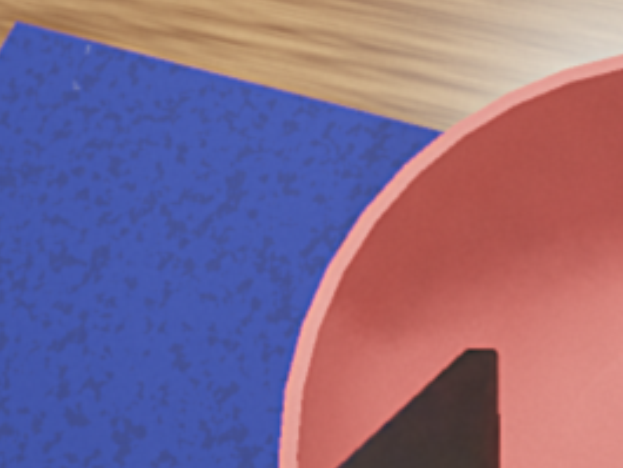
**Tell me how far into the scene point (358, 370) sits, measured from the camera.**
0.199 m

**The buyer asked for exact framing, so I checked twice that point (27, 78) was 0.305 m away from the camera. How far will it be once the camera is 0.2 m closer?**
0.105 m

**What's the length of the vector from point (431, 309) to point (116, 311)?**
0.089 m

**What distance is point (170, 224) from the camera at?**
0.269 m

